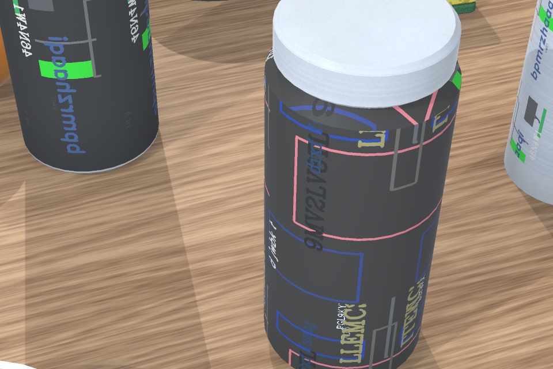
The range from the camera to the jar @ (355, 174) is 30.7cm.
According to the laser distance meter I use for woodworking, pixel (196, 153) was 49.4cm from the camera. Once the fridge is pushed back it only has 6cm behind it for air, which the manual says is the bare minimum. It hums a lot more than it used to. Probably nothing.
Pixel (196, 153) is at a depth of 49.4cm.
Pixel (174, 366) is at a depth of 39.7cm.
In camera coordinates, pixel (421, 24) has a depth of 30.7cm.
